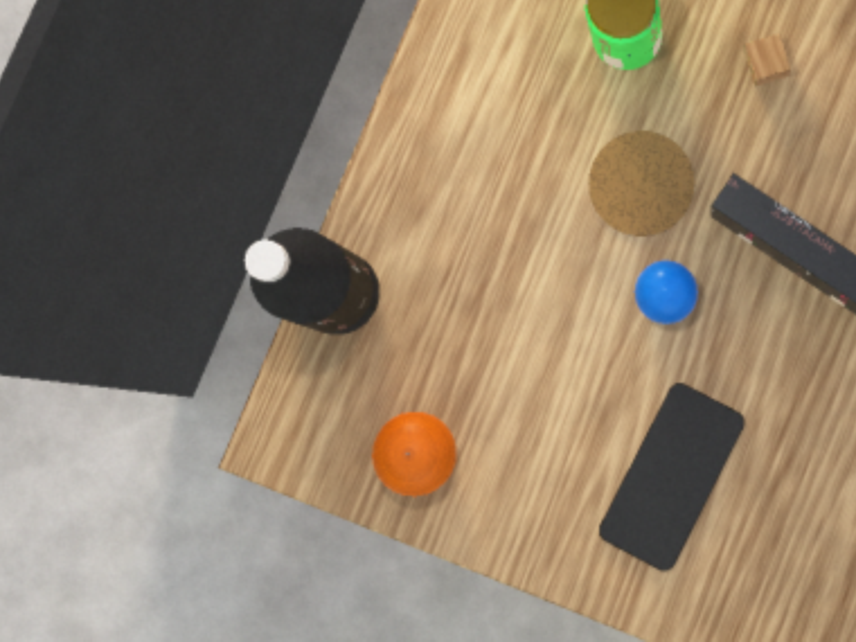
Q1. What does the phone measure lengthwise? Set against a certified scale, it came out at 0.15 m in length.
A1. 0.15 m

